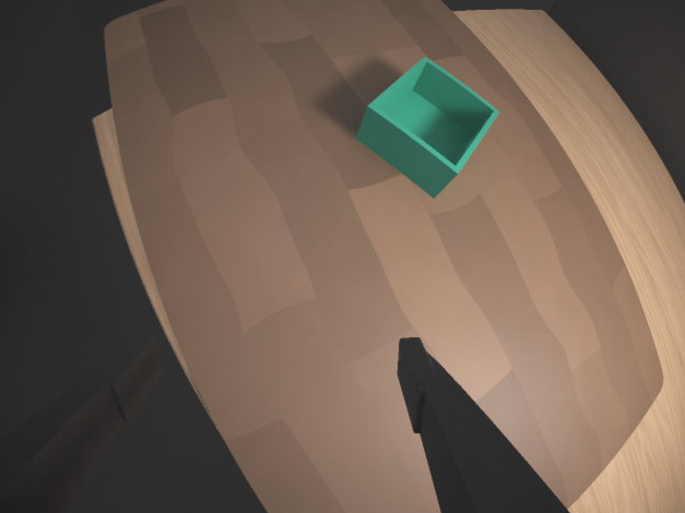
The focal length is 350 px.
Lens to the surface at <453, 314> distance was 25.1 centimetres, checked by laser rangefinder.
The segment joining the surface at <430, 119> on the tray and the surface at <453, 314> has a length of 17.7 centimetres.
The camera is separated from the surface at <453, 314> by 25.1 centimetres.
